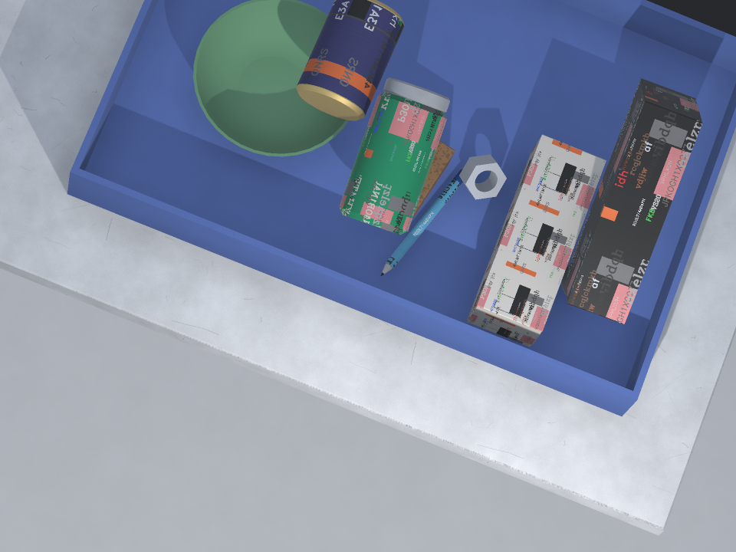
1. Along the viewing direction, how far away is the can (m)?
Depth: 3.06 meters.
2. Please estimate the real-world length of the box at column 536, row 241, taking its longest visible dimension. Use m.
It's 0.2 meters long.
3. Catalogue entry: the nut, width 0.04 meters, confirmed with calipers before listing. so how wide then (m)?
0.04 meters, as you mentioned.
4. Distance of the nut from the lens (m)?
The camera is 3.32 meters from the nut.
